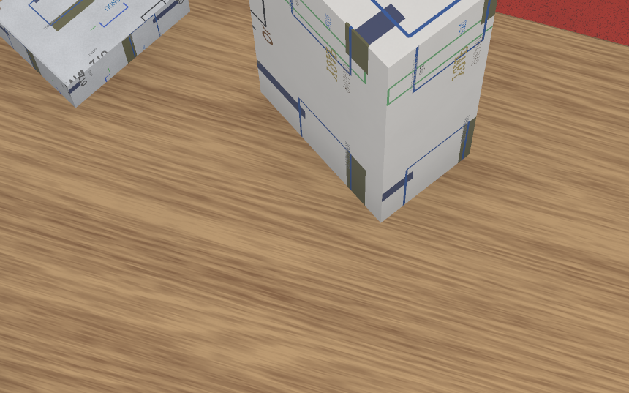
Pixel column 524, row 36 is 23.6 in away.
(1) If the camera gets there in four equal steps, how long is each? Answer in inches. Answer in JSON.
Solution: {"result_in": 5.9}
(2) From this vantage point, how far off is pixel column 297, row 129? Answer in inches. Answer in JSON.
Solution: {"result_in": 22.8}
